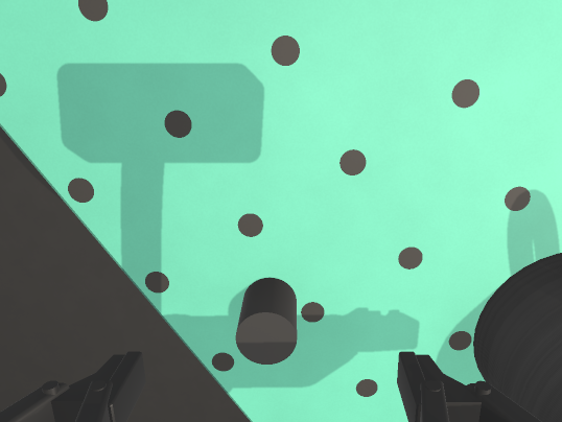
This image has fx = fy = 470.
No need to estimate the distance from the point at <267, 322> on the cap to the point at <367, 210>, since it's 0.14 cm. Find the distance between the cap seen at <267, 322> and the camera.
17.4 cm
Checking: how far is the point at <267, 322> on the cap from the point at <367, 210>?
I think there's been a mix-up: it looks like 6 cm, not 0.14 cm.
